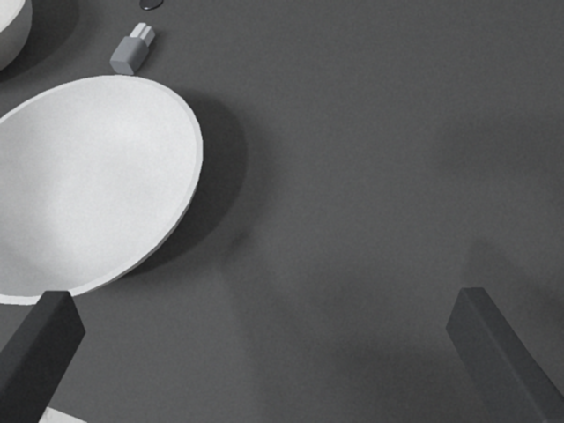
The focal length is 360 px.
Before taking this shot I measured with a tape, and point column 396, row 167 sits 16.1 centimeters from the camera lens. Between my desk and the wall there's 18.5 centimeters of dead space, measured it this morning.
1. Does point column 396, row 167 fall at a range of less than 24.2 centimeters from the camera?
Yep.
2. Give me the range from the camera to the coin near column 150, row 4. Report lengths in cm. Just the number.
23.9
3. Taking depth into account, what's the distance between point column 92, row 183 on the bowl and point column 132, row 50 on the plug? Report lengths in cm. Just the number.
8.5
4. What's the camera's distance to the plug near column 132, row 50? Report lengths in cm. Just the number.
20.5
